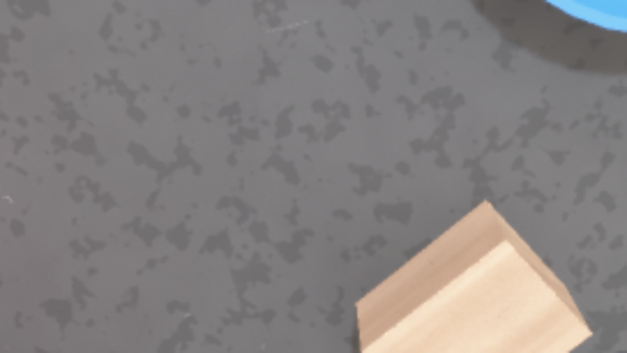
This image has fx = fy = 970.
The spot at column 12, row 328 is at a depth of 28.8 centimeters.
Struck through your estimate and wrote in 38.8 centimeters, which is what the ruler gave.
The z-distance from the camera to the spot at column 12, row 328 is 38.8 centimeters.
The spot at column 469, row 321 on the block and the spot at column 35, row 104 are 17.7 centimeters apart.
